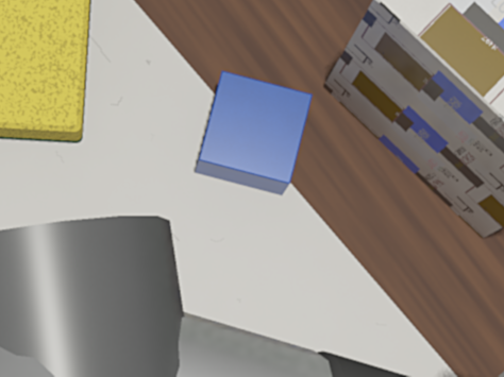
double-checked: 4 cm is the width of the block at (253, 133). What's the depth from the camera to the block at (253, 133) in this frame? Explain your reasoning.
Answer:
True size ≈ 4.0 cm (your figure)
Edges: (209, 122), (298, 145)
Apparent size = sqrt((298 - 209)^2 + (145 - 122)^2) = 92 px
Focal length ≈ 1880 px
Distance from the camera = focal length * true size / apparent size = 1880 * 4.0 / 92 = 81.7 cm
